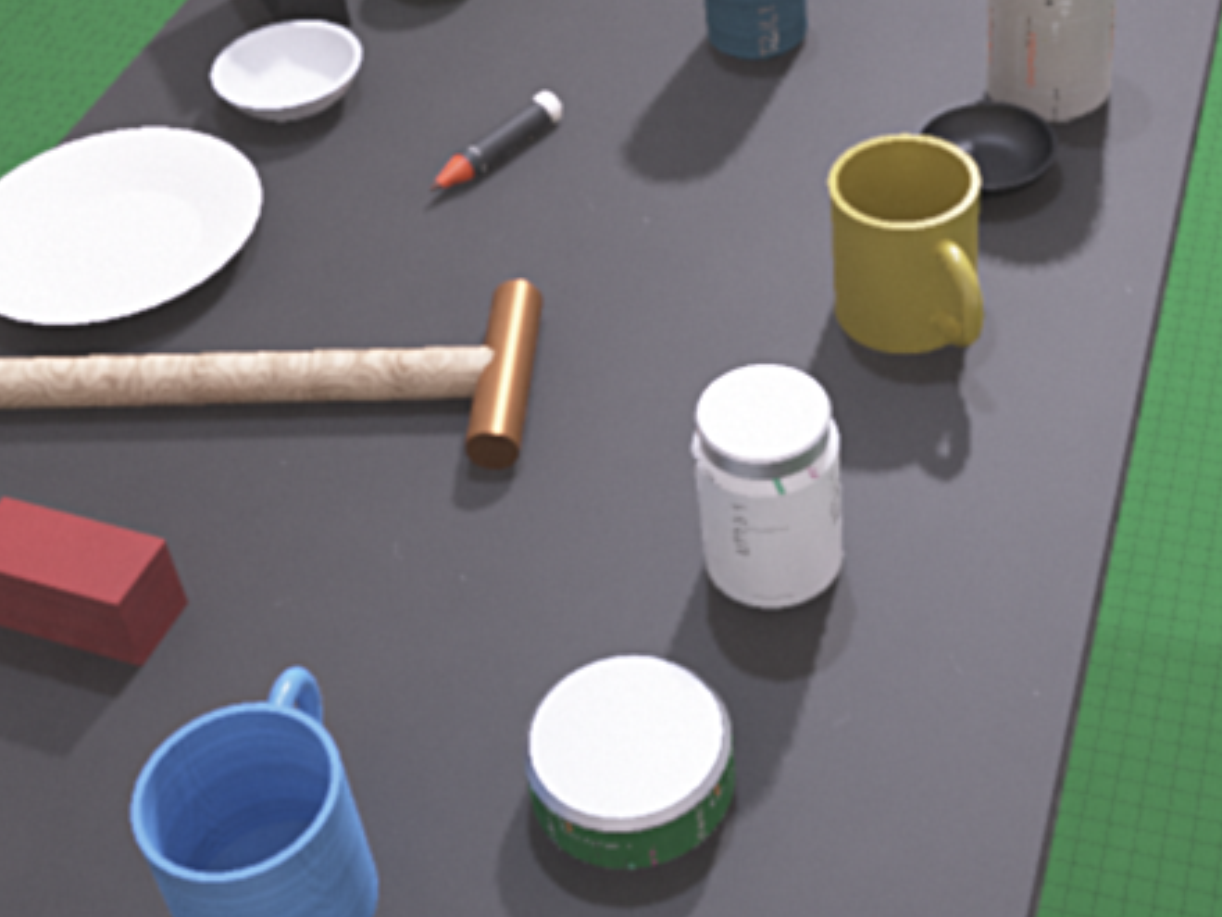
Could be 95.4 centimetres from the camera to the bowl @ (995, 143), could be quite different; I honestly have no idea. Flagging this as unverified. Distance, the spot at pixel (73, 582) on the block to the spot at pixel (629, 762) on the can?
26.9 centimetres.

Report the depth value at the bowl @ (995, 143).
112.8 centimetres.

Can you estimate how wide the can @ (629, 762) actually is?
8.2 centimetres.

